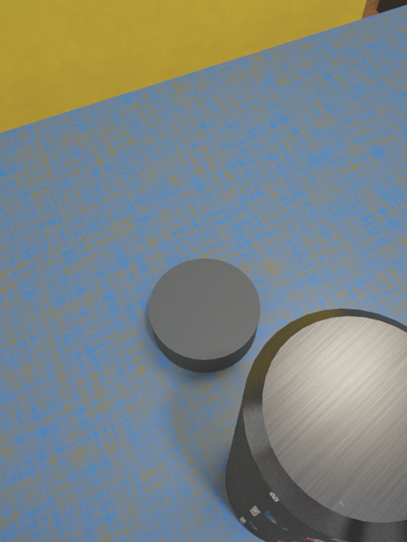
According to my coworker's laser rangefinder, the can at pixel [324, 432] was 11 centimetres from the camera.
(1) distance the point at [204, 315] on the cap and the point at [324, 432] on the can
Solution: Approximately 14.7 centimetres.
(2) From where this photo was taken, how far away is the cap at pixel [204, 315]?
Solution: Approximately 25.3 centimetres.
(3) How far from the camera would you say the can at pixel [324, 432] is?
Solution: 11 centimetres.
